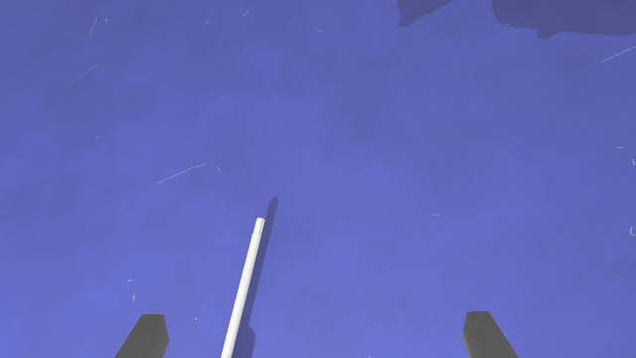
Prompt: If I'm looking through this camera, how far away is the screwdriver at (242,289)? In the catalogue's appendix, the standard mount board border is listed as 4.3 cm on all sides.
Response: Approximately 22 cm.

